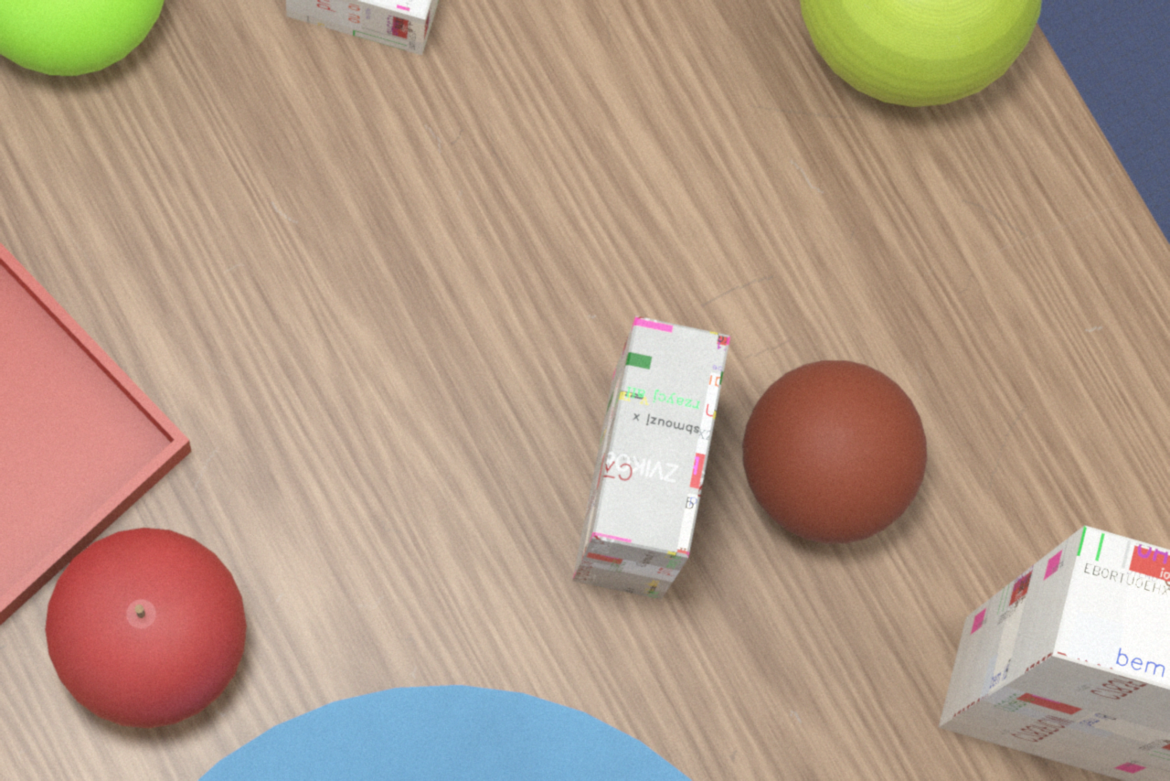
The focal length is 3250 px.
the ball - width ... 0.055 meters
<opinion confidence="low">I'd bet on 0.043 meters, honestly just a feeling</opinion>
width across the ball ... 0.055 meters
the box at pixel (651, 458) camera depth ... 0.942 meters
